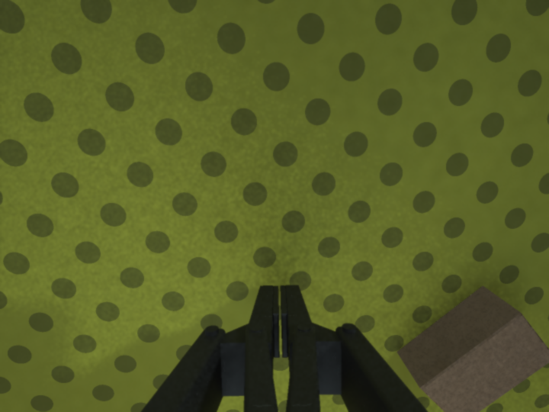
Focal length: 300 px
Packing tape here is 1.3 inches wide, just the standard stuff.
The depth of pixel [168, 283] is 6.1 inches.
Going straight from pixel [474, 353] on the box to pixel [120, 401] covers 7.7 inches.
